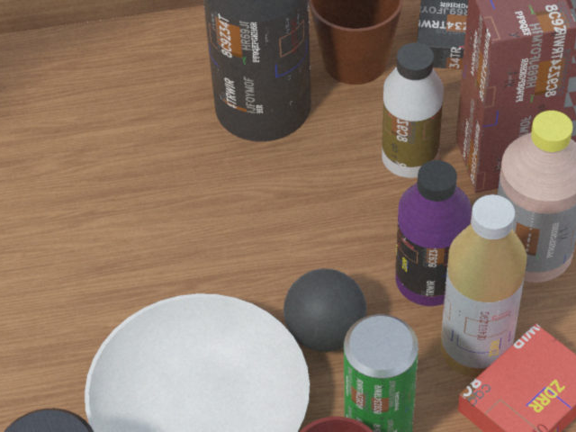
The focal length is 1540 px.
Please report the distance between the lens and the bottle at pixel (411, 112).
50.4 inches
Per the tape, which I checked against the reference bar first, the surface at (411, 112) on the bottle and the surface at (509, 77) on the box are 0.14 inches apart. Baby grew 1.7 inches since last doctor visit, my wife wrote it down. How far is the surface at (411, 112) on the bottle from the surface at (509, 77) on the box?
Roughly 3.8 inches. The 0.14 inches figure must have the wrong number or unit.
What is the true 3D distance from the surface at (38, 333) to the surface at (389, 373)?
13.1 inches
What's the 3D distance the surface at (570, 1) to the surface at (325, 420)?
52.5 inches
